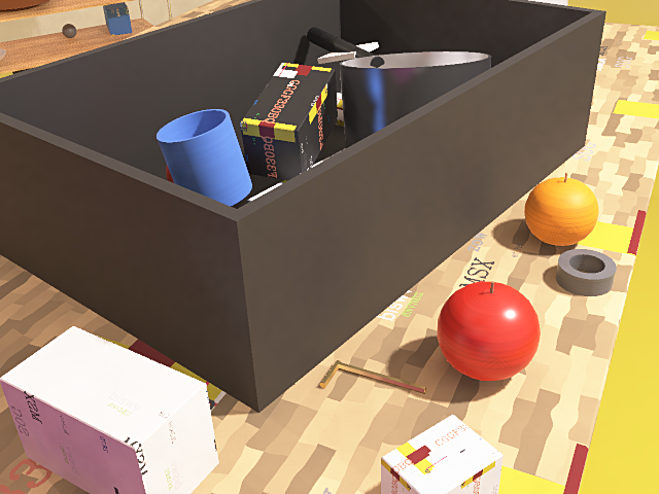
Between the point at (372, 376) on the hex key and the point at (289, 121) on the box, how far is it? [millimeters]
298 mm.
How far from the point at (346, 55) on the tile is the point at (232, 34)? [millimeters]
148 mm.
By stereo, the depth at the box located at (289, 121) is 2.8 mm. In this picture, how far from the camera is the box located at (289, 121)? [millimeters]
I think there's been a mix-up: it looks like 766 mm, not 2.8 mm.
